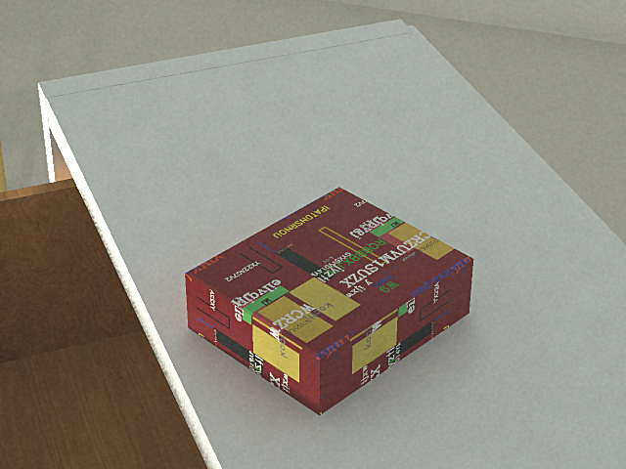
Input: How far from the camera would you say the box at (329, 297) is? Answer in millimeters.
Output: 538
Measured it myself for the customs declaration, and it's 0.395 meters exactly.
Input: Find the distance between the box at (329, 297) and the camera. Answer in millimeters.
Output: 395
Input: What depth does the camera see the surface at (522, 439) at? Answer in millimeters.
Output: 380
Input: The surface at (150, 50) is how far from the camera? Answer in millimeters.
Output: 2947
